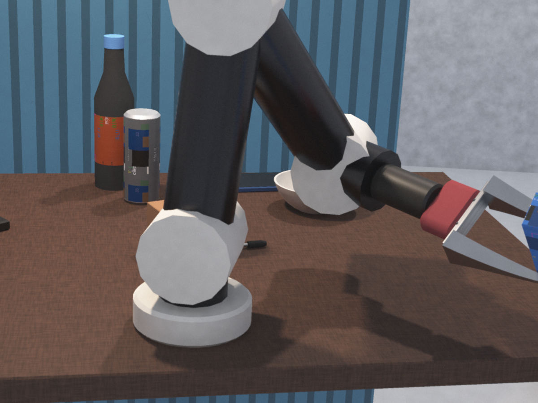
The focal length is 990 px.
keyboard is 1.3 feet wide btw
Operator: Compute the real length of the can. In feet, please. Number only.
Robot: 0.5
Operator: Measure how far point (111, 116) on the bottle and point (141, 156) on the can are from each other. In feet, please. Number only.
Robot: 0.3
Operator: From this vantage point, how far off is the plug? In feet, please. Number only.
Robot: 4.3
